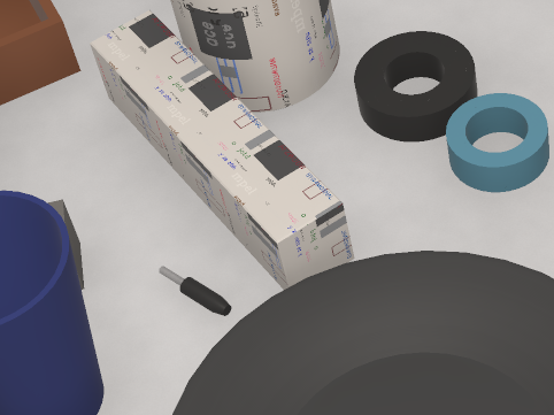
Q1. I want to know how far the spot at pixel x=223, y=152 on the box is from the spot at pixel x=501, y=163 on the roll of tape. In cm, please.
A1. 13.9 cm

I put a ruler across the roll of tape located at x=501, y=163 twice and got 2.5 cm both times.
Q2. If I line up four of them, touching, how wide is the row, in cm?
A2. 10 cm

